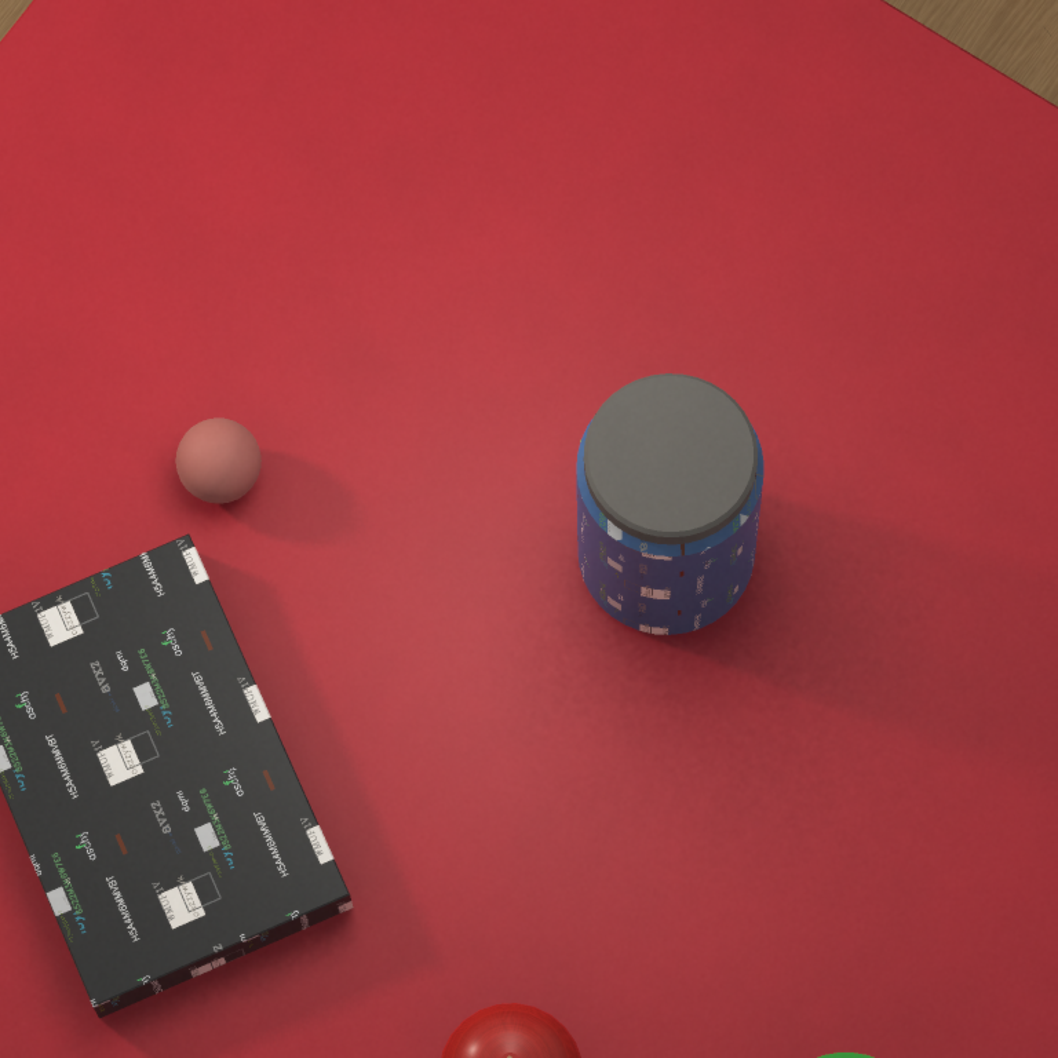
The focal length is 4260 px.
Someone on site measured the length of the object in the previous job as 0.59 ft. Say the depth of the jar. Around 6.5 ft.
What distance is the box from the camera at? Around 6.8 ft.
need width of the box Around 0.4 ft.
